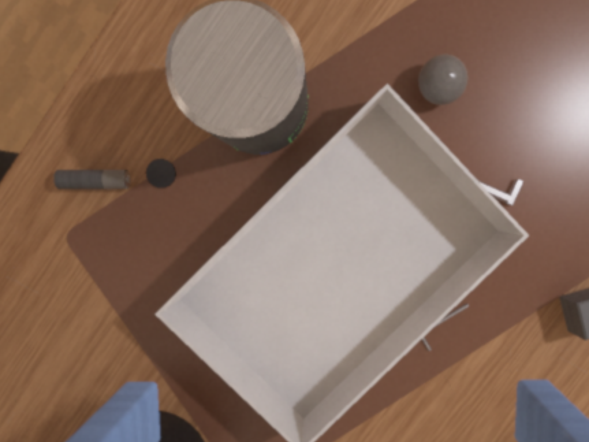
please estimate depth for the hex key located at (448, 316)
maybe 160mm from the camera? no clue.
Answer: The camera is 377mm from the hex key located at (448, 316).
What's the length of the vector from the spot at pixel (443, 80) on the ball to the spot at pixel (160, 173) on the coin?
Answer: Just about 215mm.
